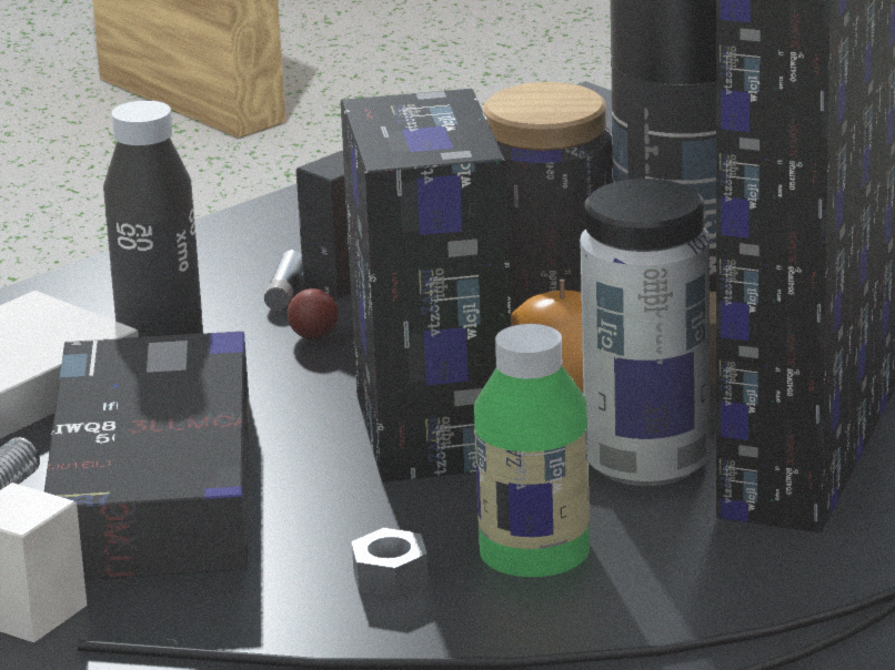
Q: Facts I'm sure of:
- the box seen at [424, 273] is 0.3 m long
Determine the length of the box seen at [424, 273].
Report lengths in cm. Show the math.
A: Physical span ≈ 30.0 cm, as given
There's nothing to calculate: the length is 30.0 cm.
